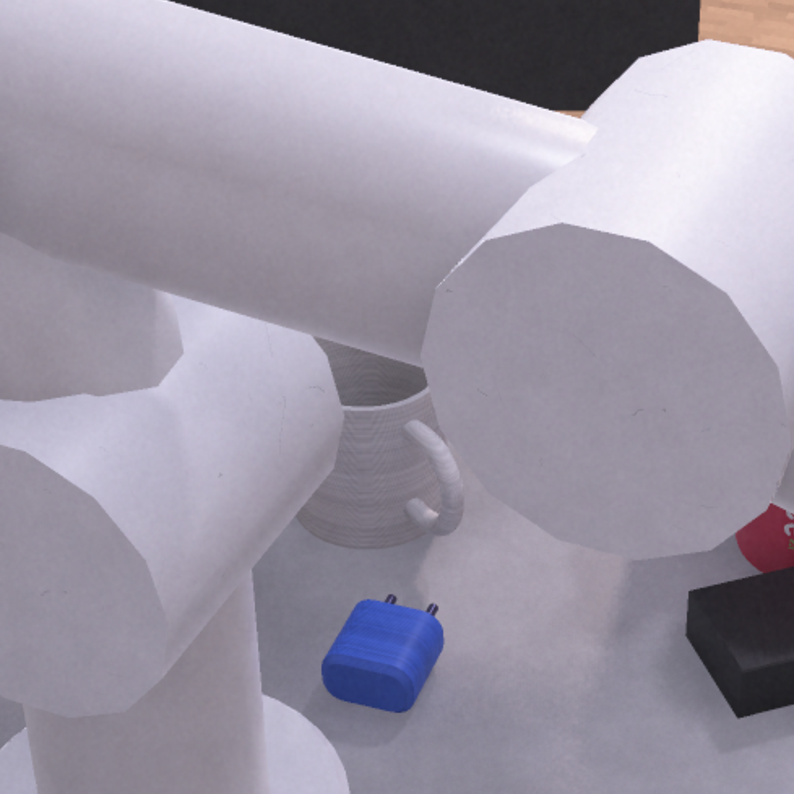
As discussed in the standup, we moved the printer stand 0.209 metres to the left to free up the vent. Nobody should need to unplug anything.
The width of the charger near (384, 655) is 0.04 metres.
